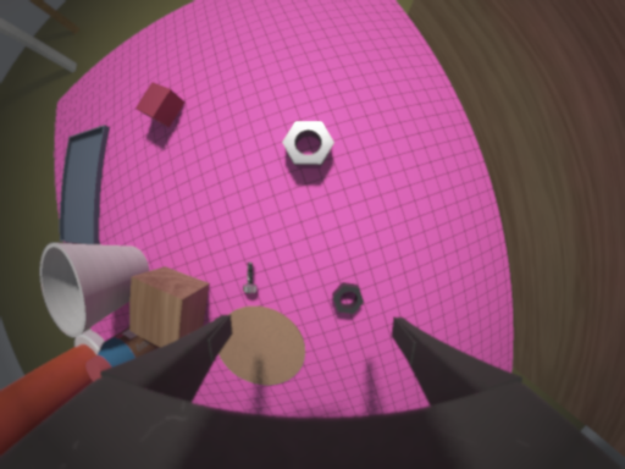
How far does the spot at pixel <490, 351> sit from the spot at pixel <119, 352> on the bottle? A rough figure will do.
The direct distance between the spot at pixel <119, 352> on the bottle and the spot at pixel <490, 351> works out to 41 cm.
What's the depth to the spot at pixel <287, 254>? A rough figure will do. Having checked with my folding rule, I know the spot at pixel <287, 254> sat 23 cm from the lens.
Seen from the camera, the spot at pixel <287, 254> lies at a depth of 23 cm.
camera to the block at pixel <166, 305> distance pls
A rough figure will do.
Seen from the camera, the block at pixel <166, 305> lies at a depth of 18 cm.
